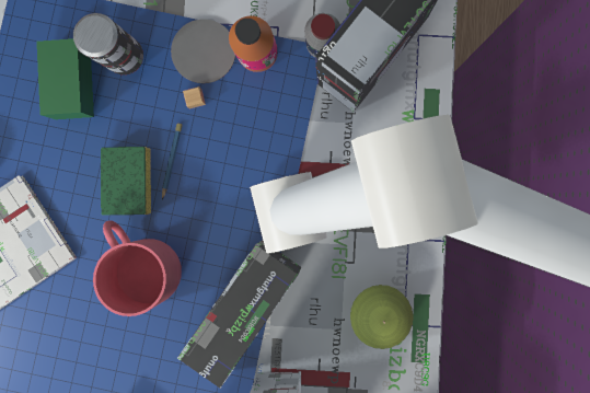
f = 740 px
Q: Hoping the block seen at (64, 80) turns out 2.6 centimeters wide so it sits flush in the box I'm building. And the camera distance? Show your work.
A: Real size ≈ 6.8 cm
Endpoints: (38, 80), (91, 77)
Size in pixels = √((91 - 38)² + (80 - 77)²) = 53 px
Distance = focal length × real size / size in pixels = 740 × 6.8 / 53 = 94.9 cm
